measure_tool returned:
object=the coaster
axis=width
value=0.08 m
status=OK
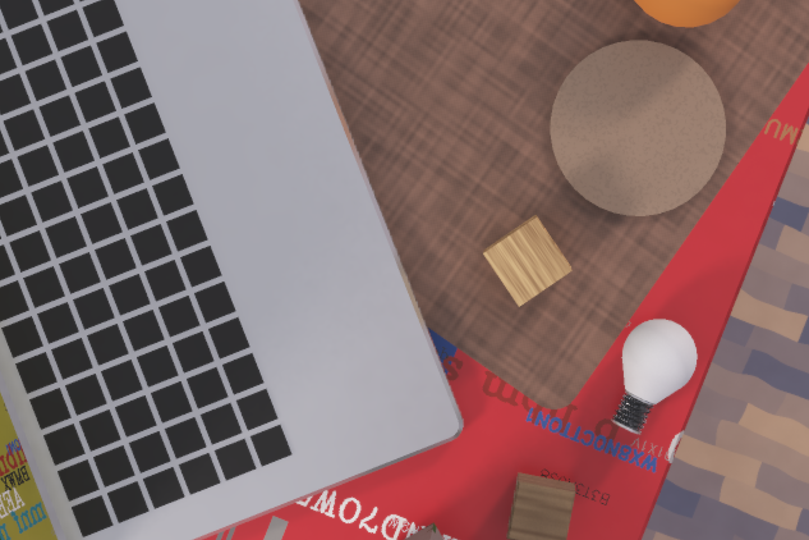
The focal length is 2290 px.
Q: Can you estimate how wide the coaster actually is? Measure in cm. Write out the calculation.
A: Real size = 8.0 cm (from the question)
There's nothing to calculate: the width is 8.0 cm.
